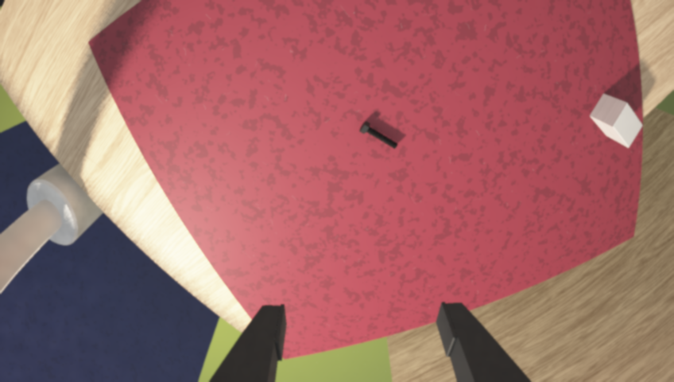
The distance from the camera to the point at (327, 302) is 37.2 cm.
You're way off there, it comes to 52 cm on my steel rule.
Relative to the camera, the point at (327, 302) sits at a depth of 52 cm.
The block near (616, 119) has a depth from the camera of 32.7 cm.
